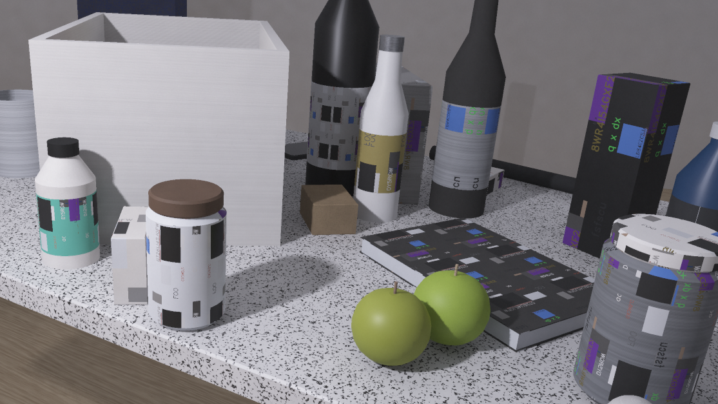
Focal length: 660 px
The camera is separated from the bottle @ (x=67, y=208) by 66 cm.
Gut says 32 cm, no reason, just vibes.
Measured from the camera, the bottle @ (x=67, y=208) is 66 cm away.
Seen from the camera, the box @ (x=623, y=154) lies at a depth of 74 cm.
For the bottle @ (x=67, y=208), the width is 6 cm.
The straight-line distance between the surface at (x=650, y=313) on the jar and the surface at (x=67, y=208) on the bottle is 52 cm.
